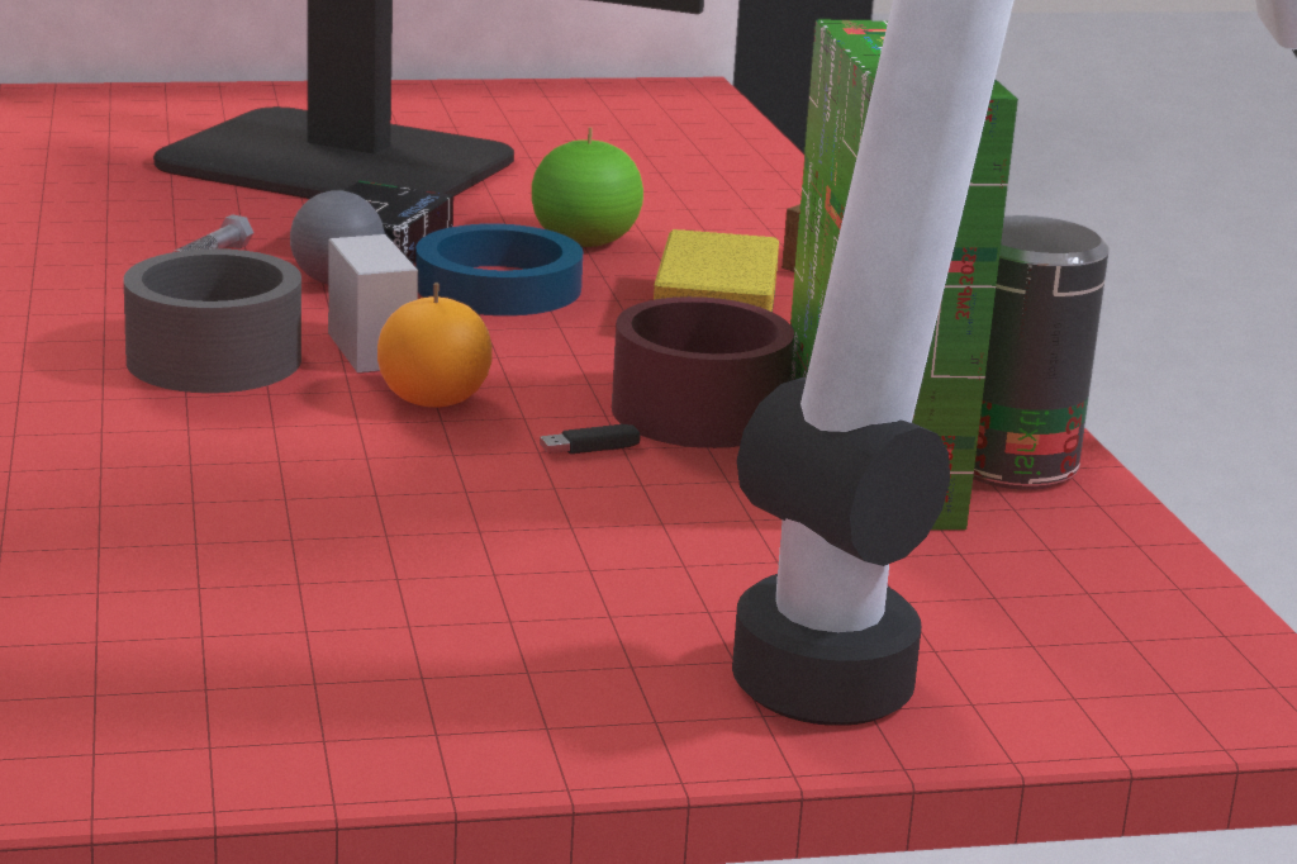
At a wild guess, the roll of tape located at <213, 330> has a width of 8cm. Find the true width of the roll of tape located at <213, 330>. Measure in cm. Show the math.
Distance from the camera ≈ 115.4 cm
Edge pixels: (124, 320), (300, 320)
Size in the image = 300 - 124 = 176 px
Focal length ≈ 2170 px
Real size = distance from the camera × size in the image / focal length = 115.4 × 176 / 2170 = 9.4 cm
